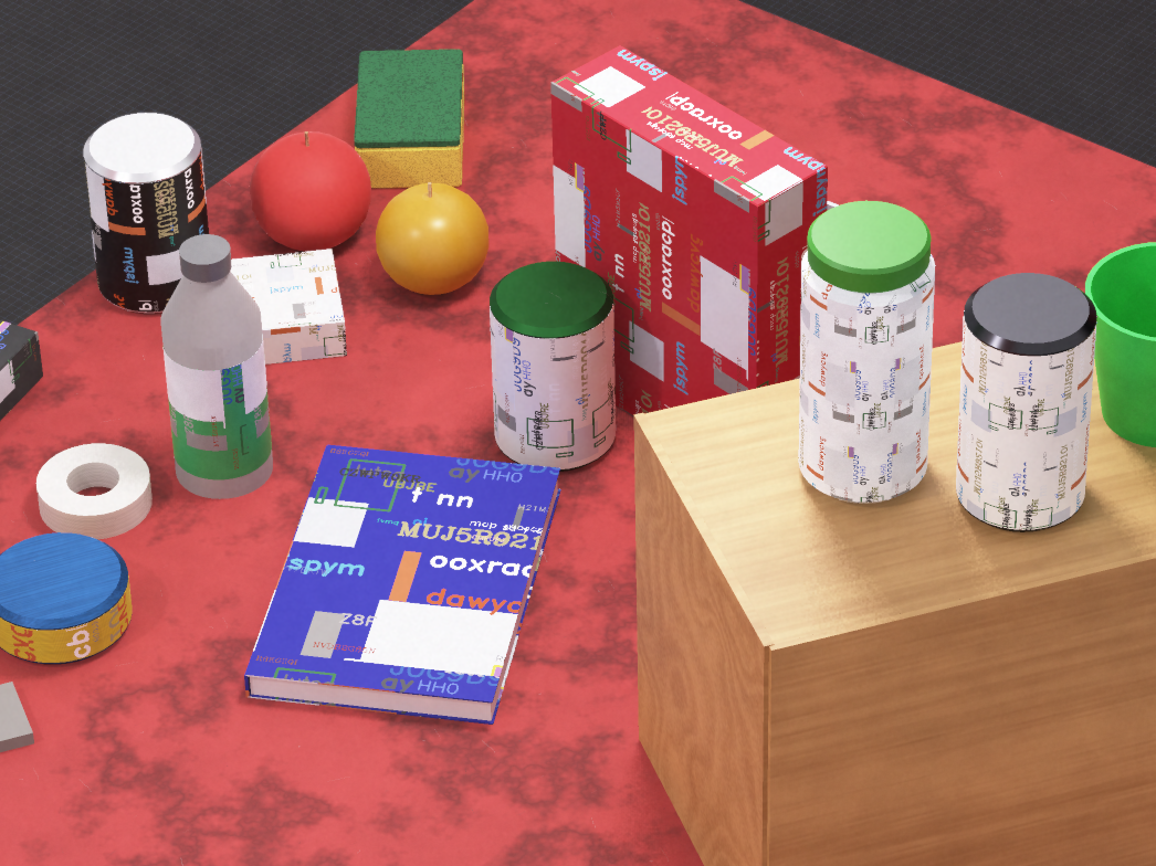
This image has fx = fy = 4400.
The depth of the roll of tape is 2.67 m.
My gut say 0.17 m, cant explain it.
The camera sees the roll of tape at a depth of 2.67 m.
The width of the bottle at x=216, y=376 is 0.06 m.
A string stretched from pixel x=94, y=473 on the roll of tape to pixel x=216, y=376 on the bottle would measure 0.12 m.
